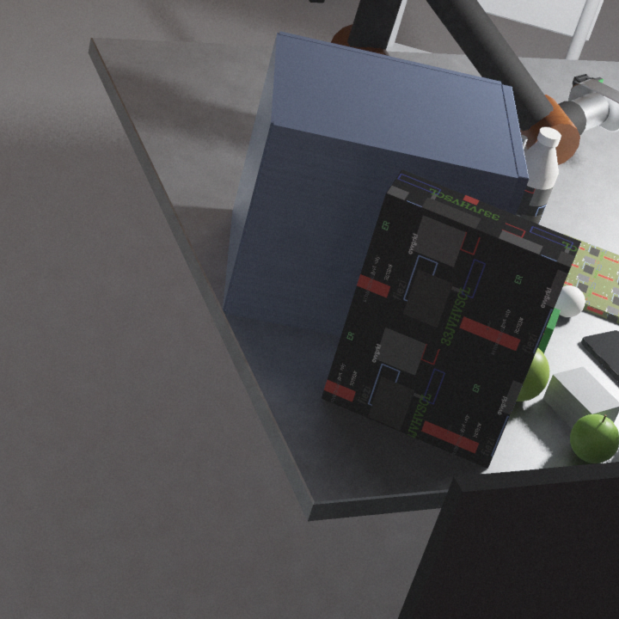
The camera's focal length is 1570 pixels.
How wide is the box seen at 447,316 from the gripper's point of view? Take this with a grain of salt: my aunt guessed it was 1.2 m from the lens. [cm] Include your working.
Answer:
Distance from the camera ~ 175.2 cm
Edges: (357, 282), (534, 355)
Size in the image = sqrt((534 - 357)**2 + (355 - 282)**2) = 191 px
True size = distance from the camera * size in the image / focal length = 175.2 * 191 / 1570 = 21.3 cm
